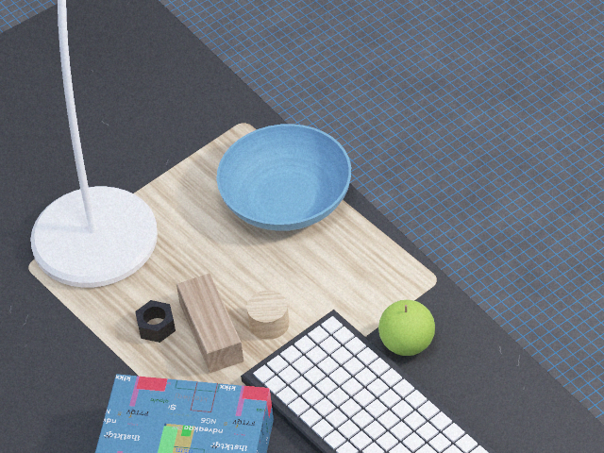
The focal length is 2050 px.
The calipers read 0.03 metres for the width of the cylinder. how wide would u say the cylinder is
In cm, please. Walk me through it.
Actual size = 3.0 cm (your figure)
Answer: 3.0 cm
